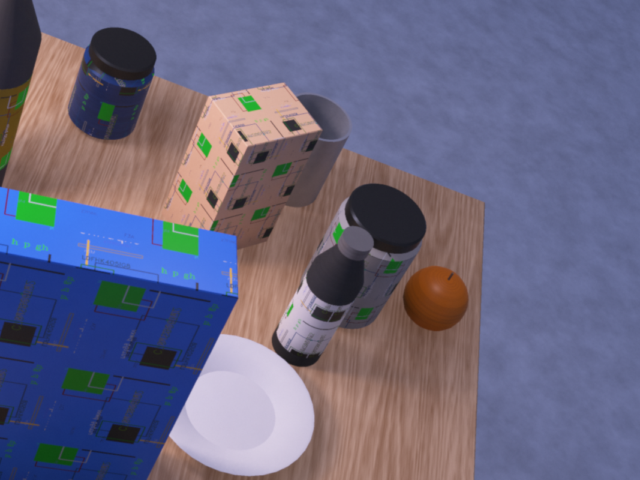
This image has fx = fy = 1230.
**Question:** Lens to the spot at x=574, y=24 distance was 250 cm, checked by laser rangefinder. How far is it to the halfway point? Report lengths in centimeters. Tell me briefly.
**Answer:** That comes to 125 cm.

